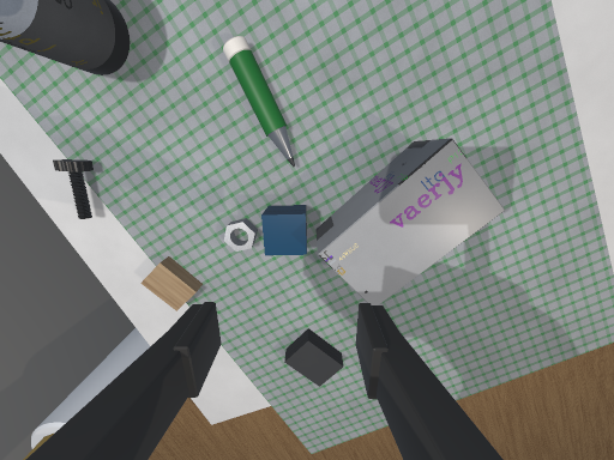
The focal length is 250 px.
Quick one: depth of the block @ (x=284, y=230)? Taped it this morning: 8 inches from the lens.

8 inches

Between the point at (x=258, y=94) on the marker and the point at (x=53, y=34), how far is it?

~5 inches

